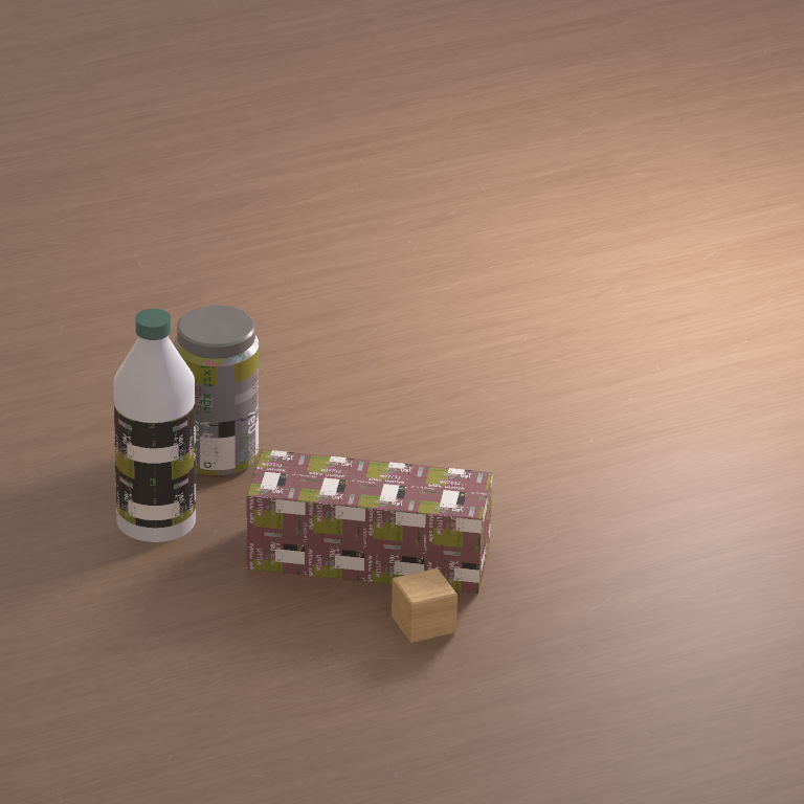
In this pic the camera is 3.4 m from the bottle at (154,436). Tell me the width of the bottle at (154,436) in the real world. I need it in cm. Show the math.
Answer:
Distance from the camera ≈ 340.0 cm (as stated)
Edge pixels: (114, 426), (193, 424)
Size in the image = √((193 - 114)² + (426 - 424)²) = 79 px
Focal length ≈ 3930 px
Real size = distance from the camera · size in the image / focal length = 340.0 · 79 / 3930 = 6.8 cm
